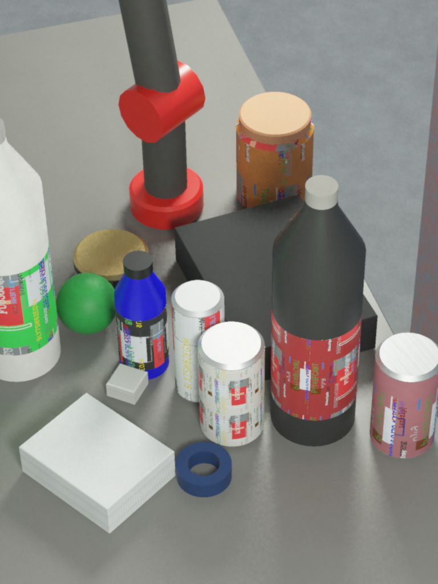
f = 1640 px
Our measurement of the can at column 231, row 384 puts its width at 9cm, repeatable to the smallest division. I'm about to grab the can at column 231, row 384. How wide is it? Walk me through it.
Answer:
Actual size ≈ 9.0 cm (given)
There's nothing to calculate: the width is 9.0 cm.
